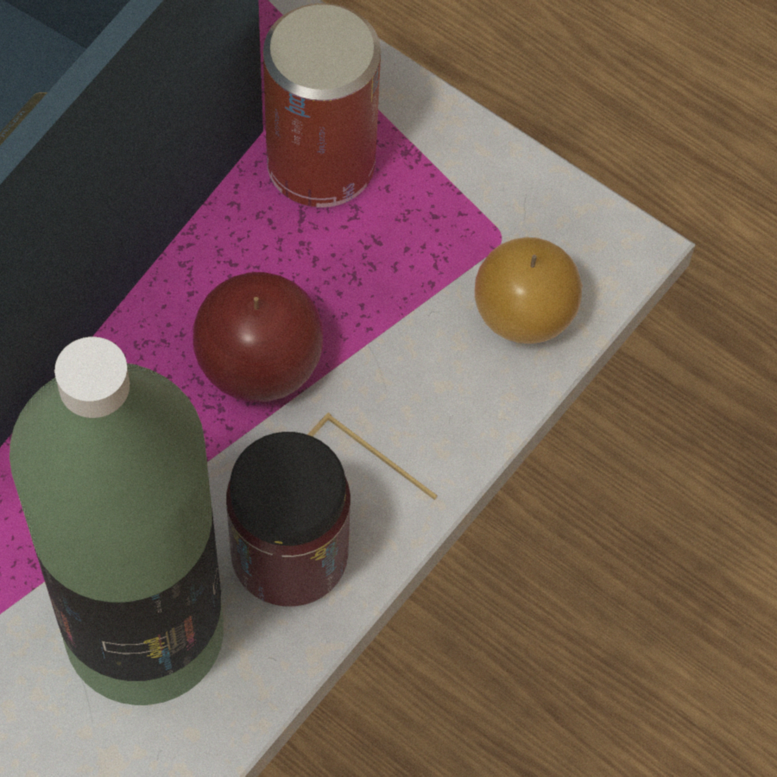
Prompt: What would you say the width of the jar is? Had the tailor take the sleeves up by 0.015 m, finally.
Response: For the jar, the width is 0.063 m.

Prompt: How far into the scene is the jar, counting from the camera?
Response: The jar is at a depth of 1.075 m.

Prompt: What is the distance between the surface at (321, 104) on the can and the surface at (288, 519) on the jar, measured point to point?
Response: A string stretched from the surface at (321, 104) on the can to the surface at (288, 519) on the jar would measure 0.245 m.

